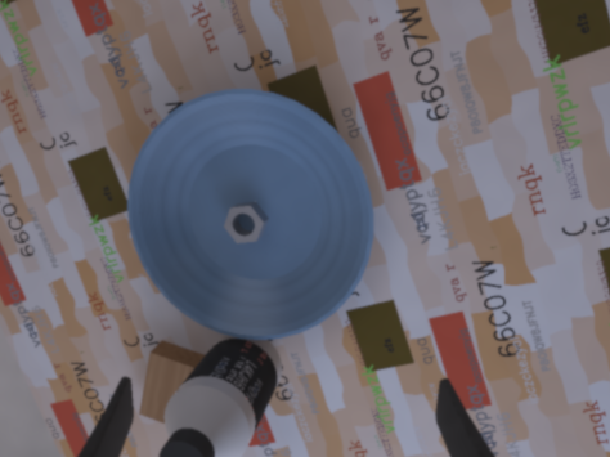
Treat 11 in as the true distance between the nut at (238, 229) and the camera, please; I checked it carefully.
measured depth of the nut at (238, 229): 11 in
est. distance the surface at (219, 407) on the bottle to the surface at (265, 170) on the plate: 4.5 in
